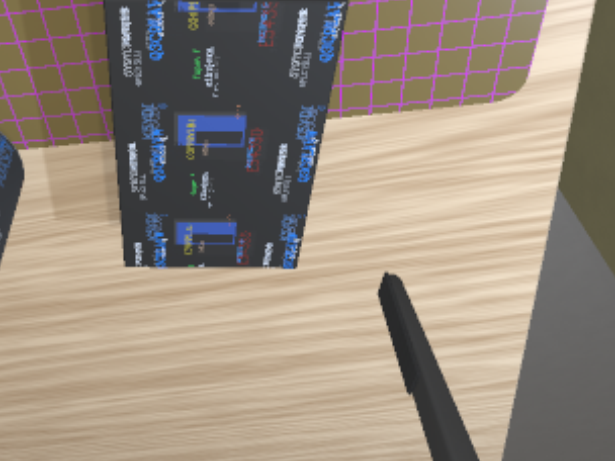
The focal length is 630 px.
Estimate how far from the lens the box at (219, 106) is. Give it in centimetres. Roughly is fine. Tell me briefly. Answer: It's roughly 25 cm from the lens.
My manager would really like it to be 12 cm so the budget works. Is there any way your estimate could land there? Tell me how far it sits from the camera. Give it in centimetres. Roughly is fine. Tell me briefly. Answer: Maybe 25 cm.
